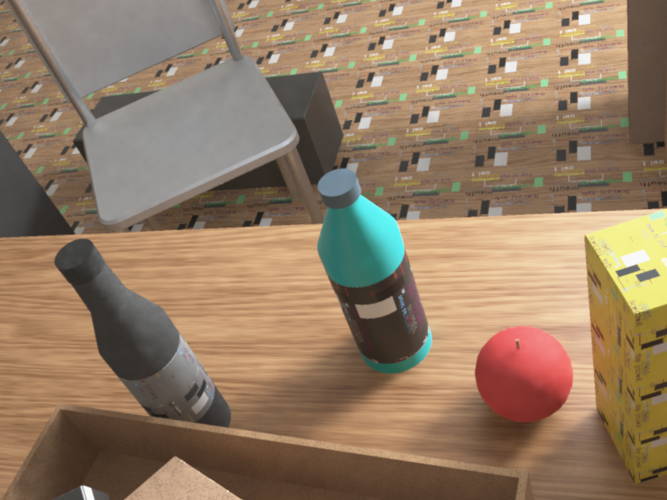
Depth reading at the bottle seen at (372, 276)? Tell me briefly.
Its depth is about 59.5 centimeters.

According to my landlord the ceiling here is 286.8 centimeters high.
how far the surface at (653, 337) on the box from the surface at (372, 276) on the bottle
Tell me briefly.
Just about 21.9 centimeters.

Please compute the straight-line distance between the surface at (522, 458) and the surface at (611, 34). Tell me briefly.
Roughly 196.6 centimeters in a straight line.

